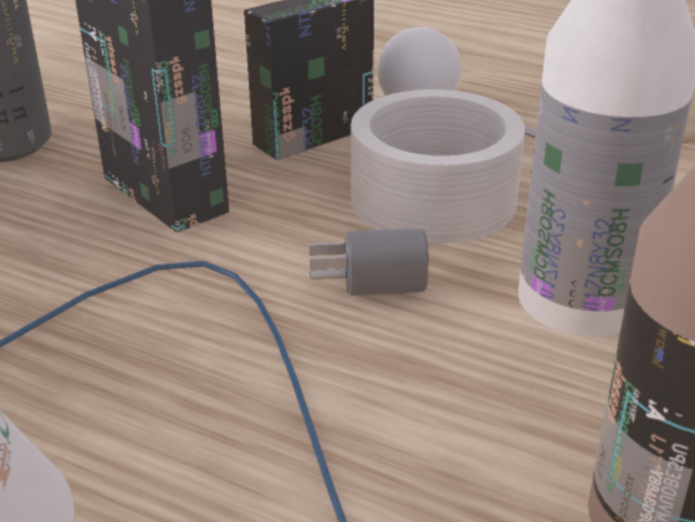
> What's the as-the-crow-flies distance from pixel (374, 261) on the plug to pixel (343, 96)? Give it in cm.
18.5
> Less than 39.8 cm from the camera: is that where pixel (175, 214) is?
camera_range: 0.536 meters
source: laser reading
Nope.
